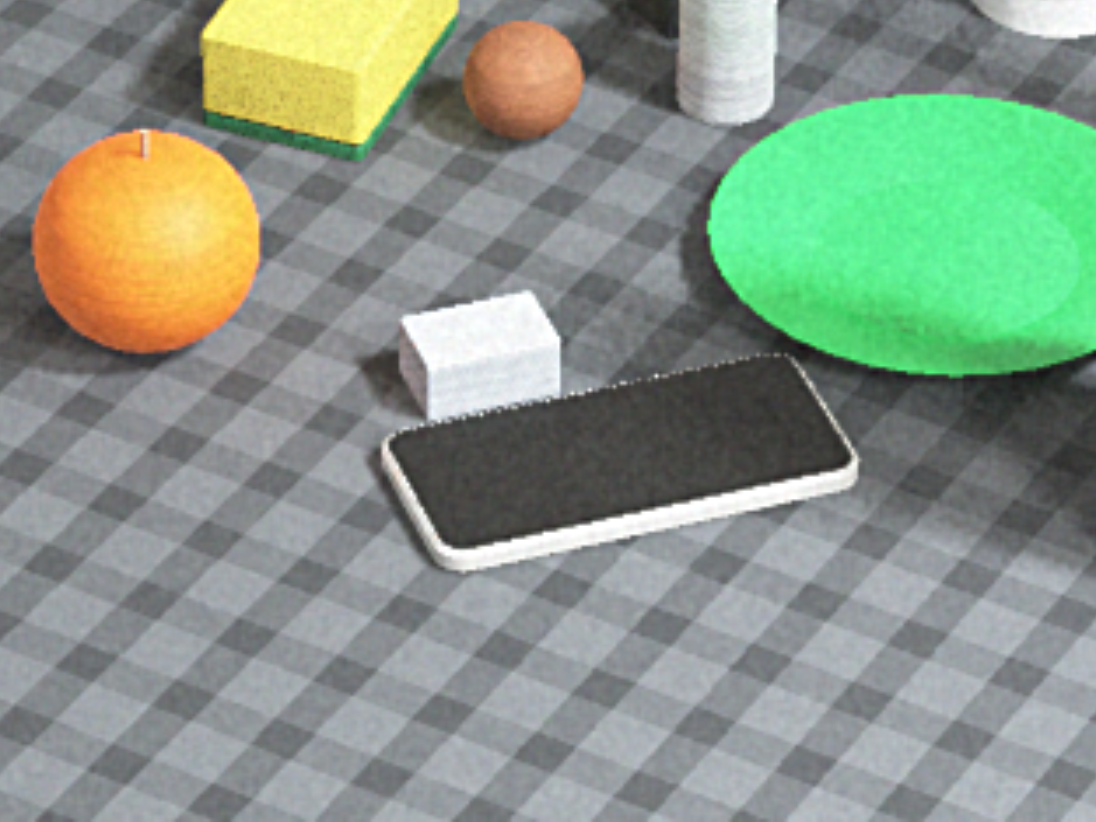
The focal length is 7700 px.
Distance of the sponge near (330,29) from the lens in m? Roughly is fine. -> 2.6 m.
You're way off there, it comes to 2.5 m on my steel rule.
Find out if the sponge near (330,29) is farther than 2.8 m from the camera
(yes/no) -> No.
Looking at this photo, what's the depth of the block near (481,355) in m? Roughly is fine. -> 2.4 m.
